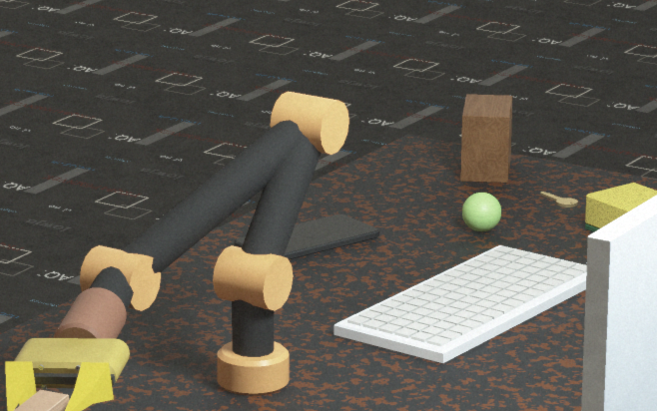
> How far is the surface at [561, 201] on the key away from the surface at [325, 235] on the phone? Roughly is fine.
about 1 foot
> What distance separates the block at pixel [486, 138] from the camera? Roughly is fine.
about 12 feet
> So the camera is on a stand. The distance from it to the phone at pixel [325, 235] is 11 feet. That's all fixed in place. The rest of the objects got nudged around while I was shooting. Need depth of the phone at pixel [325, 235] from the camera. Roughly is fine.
11 feet
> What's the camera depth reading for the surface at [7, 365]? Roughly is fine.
about 9 feet
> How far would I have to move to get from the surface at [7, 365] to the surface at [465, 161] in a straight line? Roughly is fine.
about 3 feet
